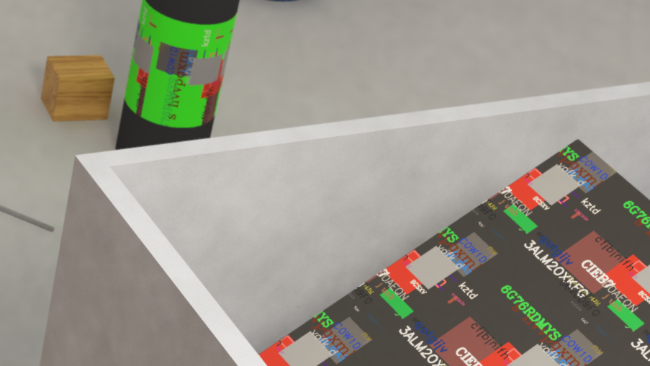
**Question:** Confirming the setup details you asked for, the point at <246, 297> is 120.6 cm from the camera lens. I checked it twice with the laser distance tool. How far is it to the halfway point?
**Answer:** 60.3 cm.

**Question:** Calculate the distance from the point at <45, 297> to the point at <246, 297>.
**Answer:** 29.2 cm.

